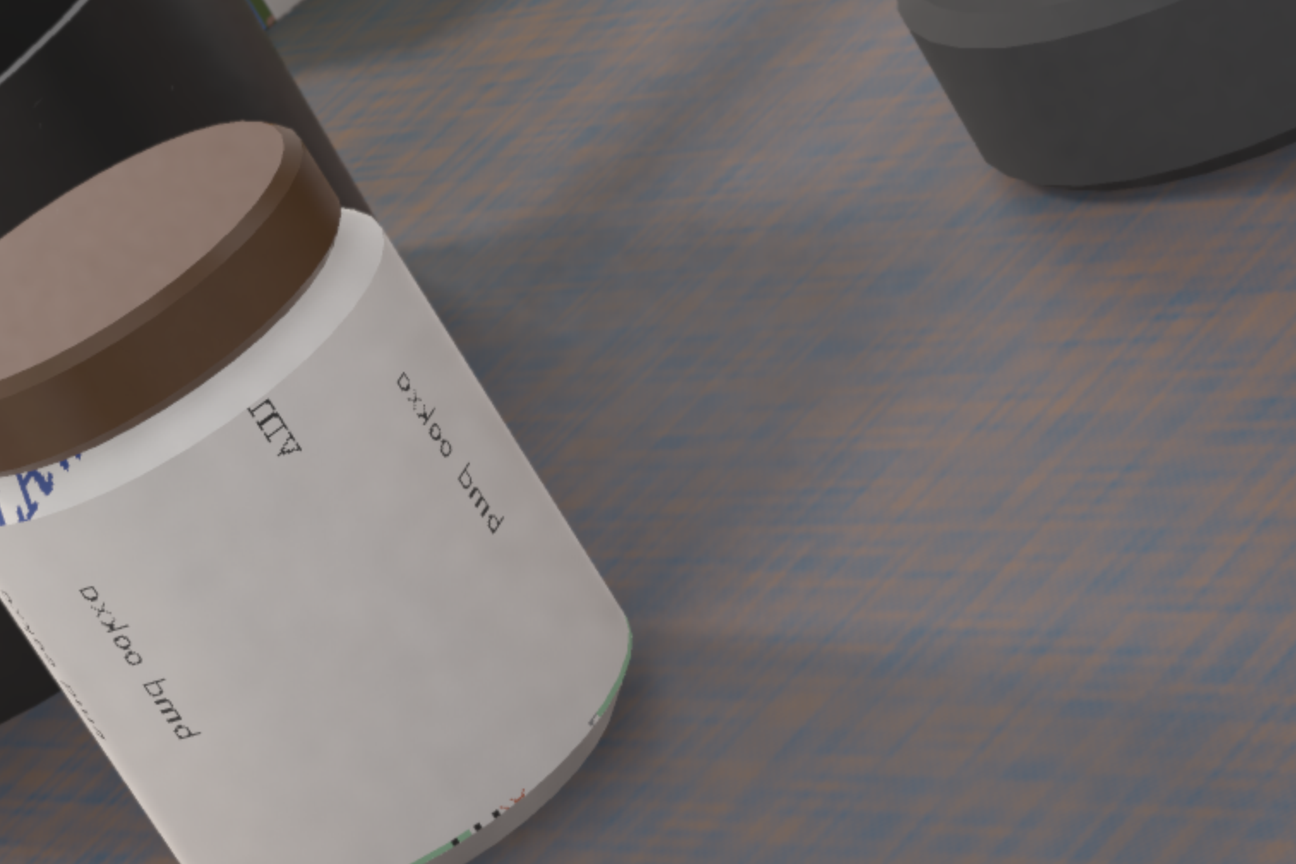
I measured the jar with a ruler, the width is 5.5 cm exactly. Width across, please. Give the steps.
True span ~ 5.5 cm (as stated)
No estimate is needed, so the answer is 5.5 cm.
